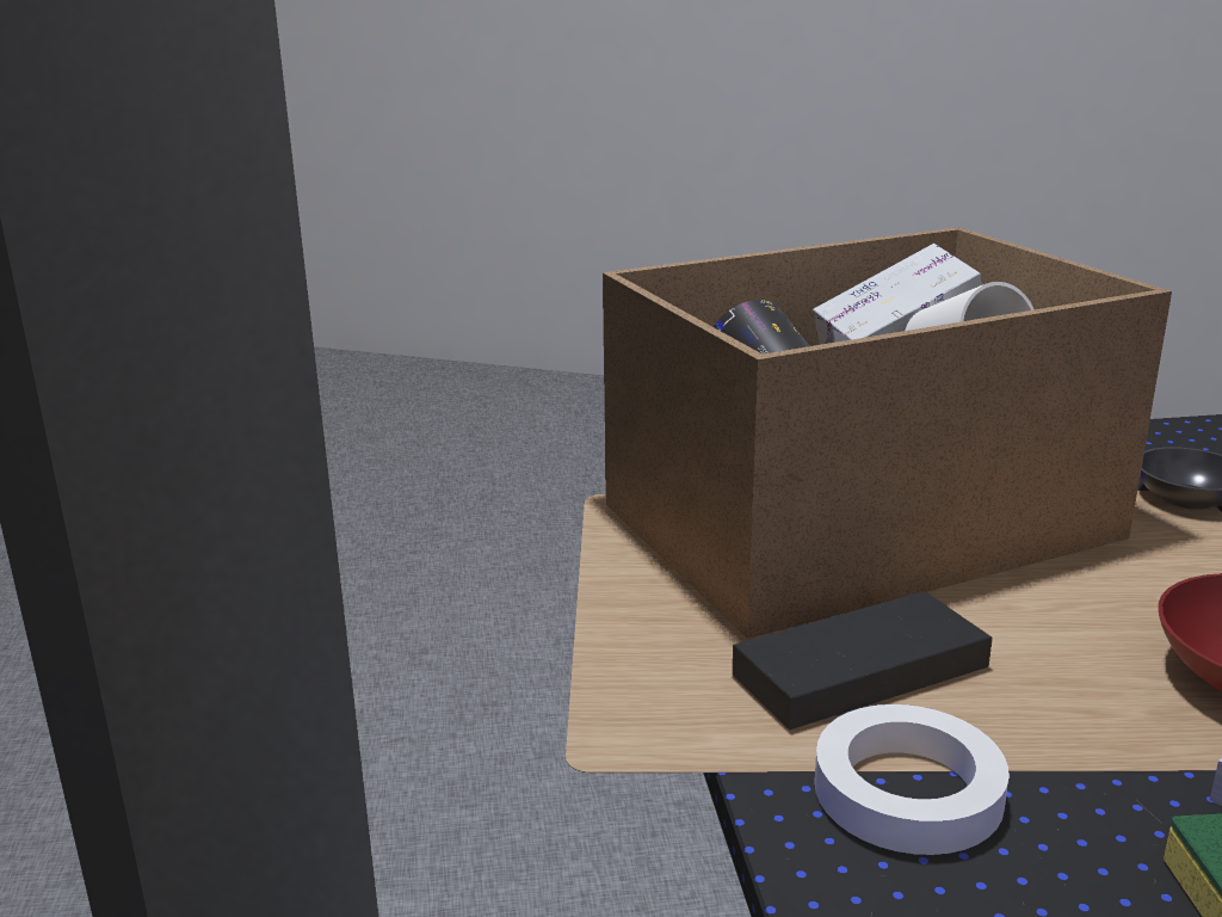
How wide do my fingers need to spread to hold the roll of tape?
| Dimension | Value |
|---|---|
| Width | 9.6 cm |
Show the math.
Physical size ~ 9.6 cm, as given
Answer: 9.6 cm
